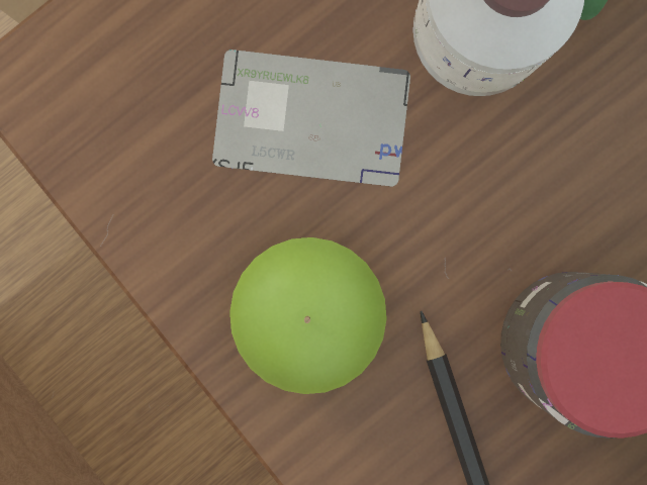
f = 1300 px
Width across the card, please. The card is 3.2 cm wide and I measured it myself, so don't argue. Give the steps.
Actual size ≈ 3.2 cm, as given
There's nothing to calculate: the width is 3.2 cm.
